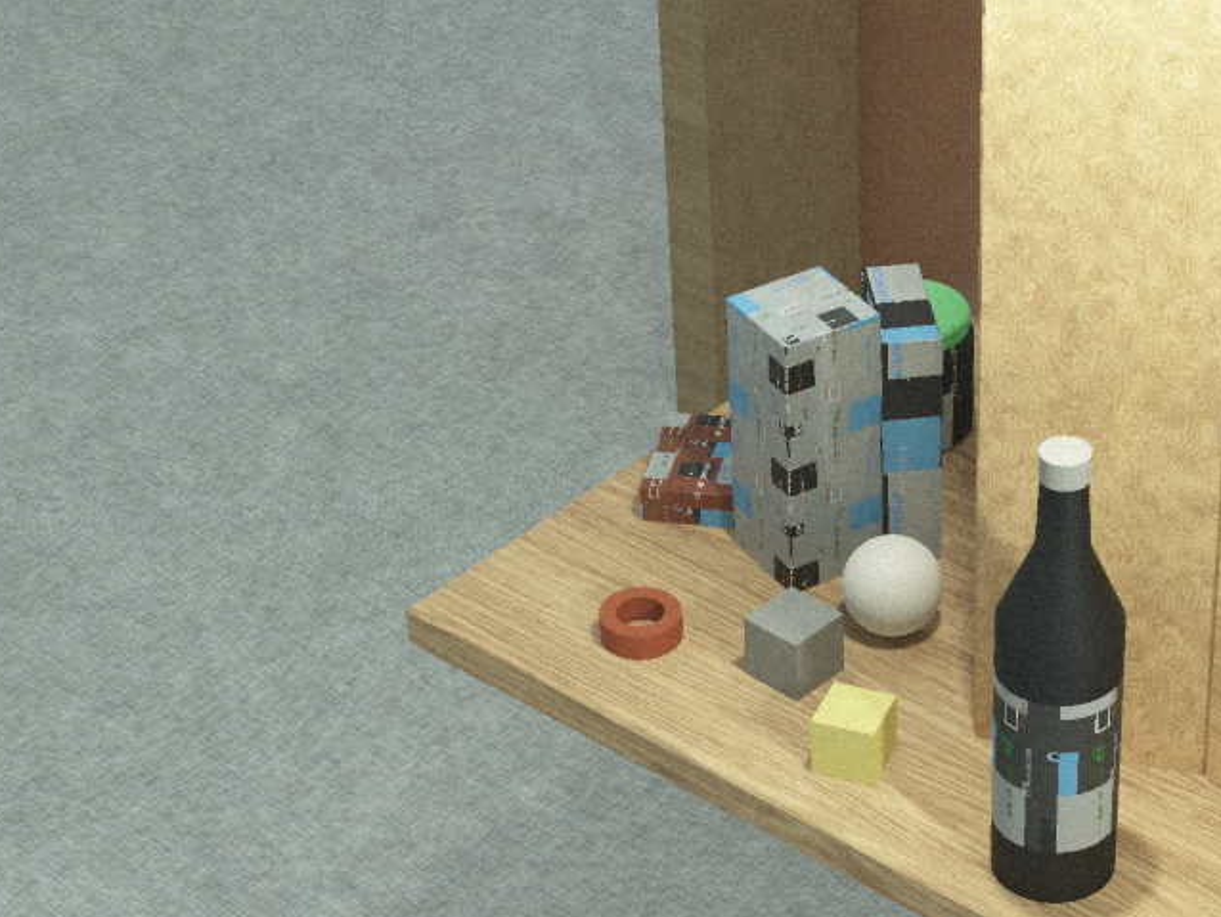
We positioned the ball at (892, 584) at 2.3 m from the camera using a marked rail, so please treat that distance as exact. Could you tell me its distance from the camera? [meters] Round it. 2.3 m
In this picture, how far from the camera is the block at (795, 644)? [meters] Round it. 2.3 m
